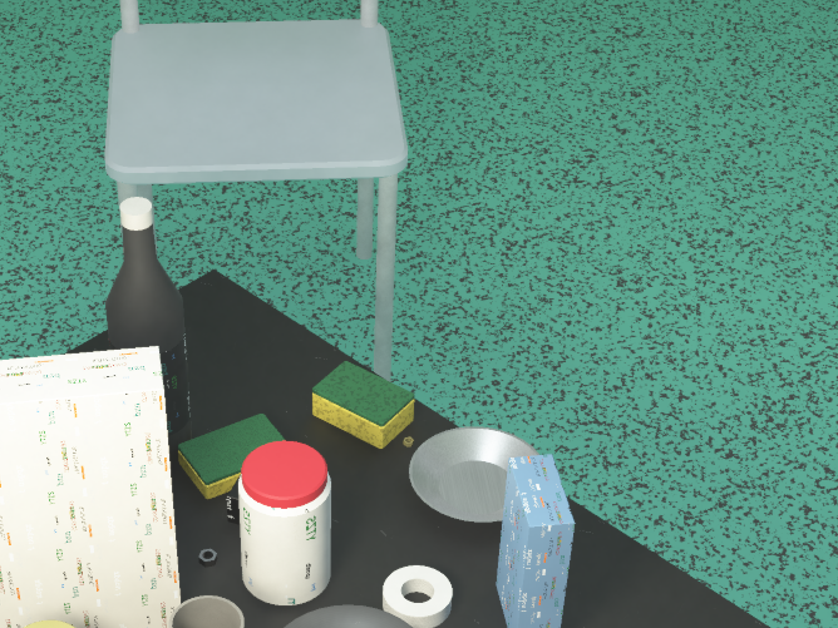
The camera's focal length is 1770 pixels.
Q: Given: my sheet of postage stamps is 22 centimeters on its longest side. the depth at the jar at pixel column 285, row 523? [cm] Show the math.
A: True size ≈ 15.9 cm
Endpoints: (284, 441), (284, 604)
Apparent size = 604 − 441 = 163 px
Depth = focal length × true size ÷ apparent size = 1770 × 15.9 ÷ 163 = 172.7 cm
